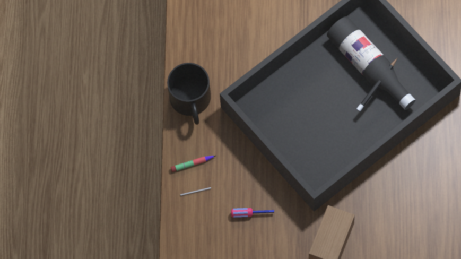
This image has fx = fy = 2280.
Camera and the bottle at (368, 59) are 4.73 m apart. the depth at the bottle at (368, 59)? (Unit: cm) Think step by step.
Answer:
Depth ≈ 473.0 cm, as given
Answer: 473.0 cm
